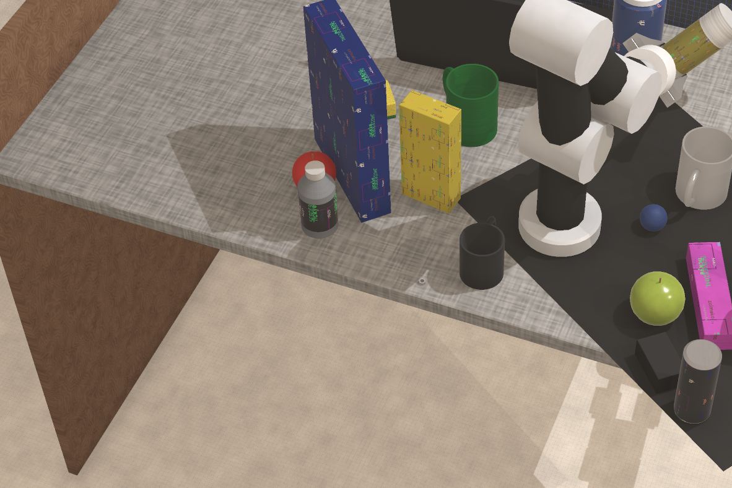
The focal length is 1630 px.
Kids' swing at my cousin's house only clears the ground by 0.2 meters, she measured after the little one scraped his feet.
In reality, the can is 0.05 meters wide.
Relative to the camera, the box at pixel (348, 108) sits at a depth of 2.41 meters.
